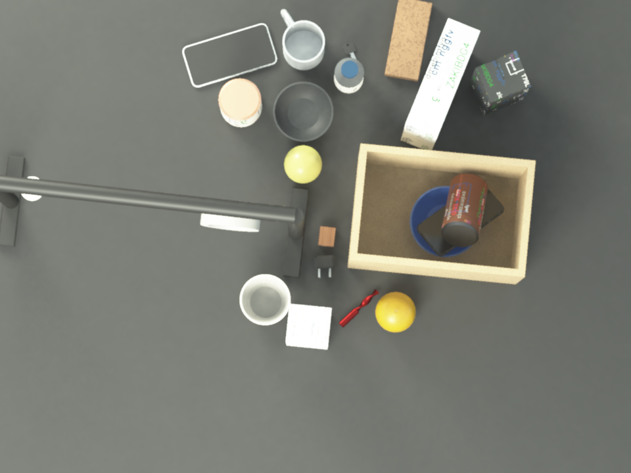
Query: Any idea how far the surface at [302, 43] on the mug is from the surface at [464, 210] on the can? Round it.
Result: 45 cm.
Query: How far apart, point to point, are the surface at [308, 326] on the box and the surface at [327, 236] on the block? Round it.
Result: 24 cm.
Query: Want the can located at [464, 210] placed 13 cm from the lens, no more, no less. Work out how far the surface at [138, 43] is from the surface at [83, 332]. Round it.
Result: 53 cm.
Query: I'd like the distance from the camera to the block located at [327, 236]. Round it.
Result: 520 cm.
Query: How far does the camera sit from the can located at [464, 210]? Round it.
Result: 506 cm.
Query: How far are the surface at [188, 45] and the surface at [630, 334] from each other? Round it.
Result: 94 cm.
